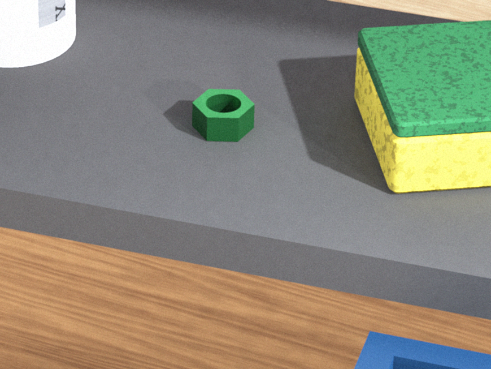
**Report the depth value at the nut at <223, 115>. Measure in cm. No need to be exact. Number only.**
82

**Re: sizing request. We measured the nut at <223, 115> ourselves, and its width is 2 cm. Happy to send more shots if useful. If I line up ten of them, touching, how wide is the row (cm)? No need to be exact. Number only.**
20

